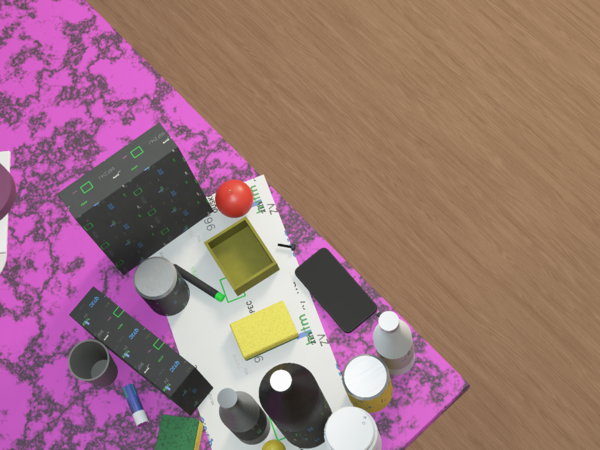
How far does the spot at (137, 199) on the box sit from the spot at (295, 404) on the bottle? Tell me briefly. Close to 0.43 metres.
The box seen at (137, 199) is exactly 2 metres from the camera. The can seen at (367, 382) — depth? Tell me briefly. Depth: 1.96 metres.
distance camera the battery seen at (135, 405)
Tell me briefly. 2.1 metres from the camera.
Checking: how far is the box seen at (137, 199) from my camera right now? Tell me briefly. I'll go with the given 2 metres.
